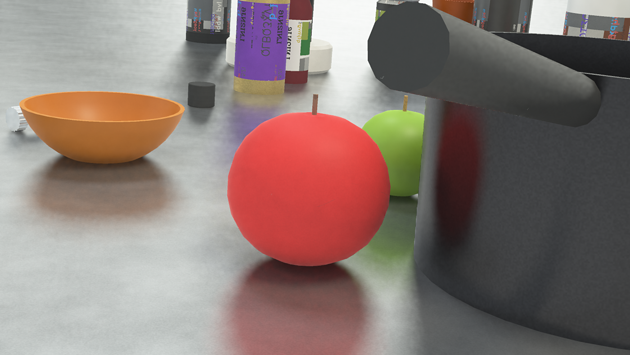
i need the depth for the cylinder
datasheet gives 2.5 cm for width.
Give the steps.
True size = 2.5 cm (from the question)
Opposite edges: (188, 94), (214, 95)
Apparent size = √((214 − 188)² + (95 − 94)²) = 26 px
Focal length ≈ 880 px
Distance = focal length × true size ÷ apparent size = 880 × 2.5 ÷ 26 = 84.6 cm
